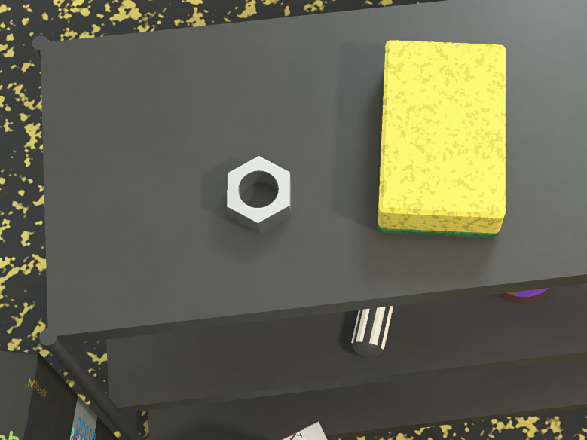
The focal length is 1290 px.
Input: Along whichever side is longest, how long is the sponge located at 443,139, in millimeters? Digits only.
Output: 101
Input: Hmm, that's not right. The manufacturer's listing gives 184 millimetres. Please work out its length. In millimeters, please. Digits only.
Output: 184
